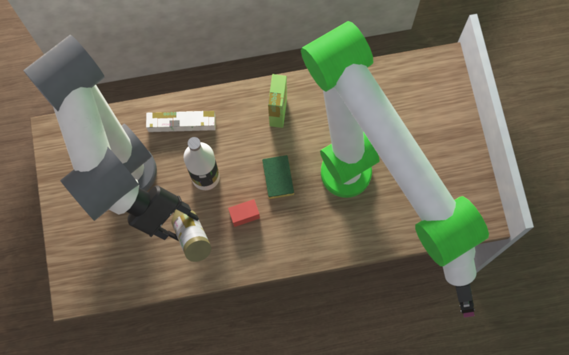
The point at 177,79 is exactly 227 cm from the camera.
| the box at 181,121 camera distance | 173 cm |
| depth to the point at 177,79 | 227 cm |
